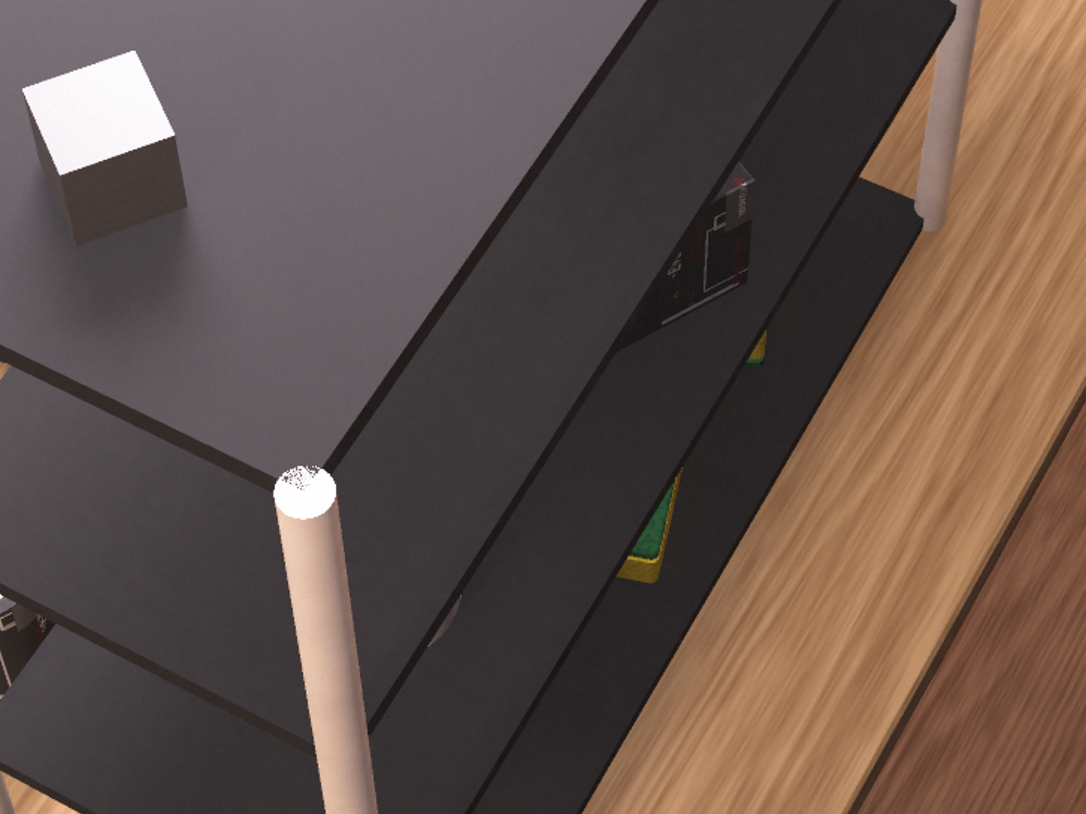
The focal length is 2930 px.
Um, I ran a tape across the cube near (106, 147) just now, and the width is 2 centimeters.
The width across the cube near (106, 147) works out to 2 centimeters.
